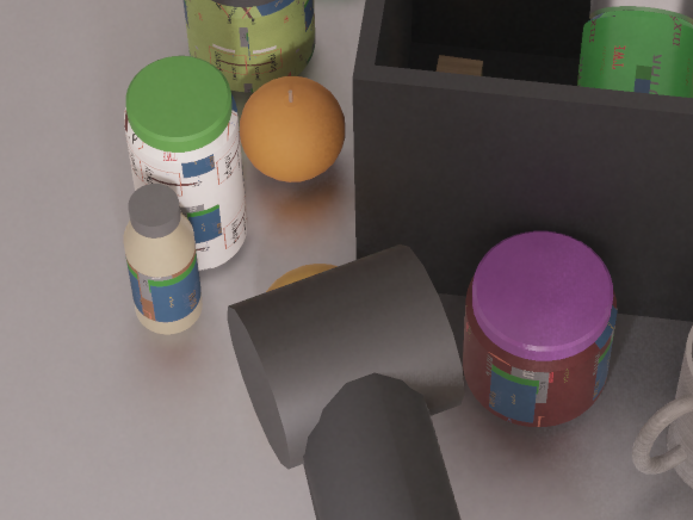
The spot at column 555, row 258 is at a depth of 1.42 m.
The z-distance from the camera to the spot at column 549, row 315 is 1.4 m.
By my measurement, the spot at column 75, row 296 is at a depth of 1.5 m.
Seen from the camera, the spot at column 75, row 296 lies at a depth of 1.5 m.
